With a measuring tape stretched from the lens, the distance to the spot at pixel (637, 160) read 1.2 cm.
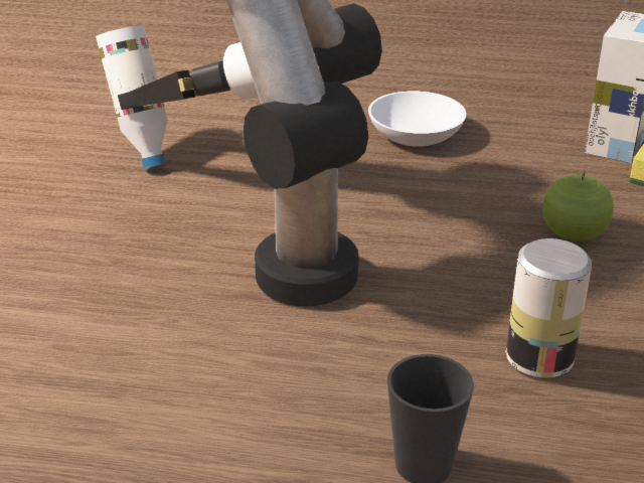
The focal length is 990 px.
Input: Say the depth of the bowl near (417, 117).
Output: 1.407 metres.
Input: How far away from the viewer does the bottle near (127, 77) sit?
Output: 1.239 metres.
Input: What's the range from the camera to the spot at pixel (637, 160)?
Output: 1.2 cm can't be right. It looks like about 1.246 metres.
